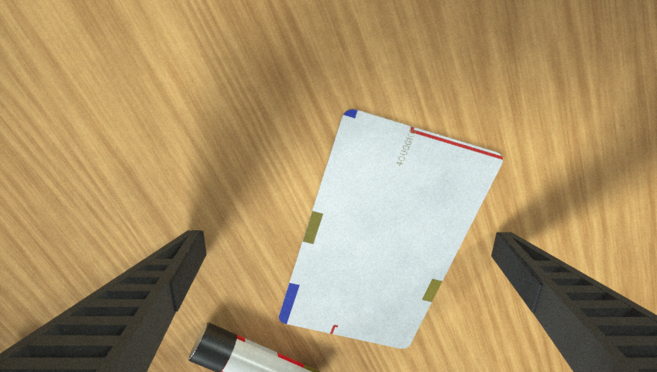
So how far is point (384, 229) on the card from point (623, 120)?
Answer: Roughly 3.2 in
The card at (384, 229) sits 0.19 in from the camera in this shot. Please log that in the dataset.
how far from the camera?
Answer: About 5 in, going by the photo. Is 0.19 in a typo?
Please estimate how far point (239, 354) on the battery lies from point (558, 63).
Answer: Roughly 5.6 in
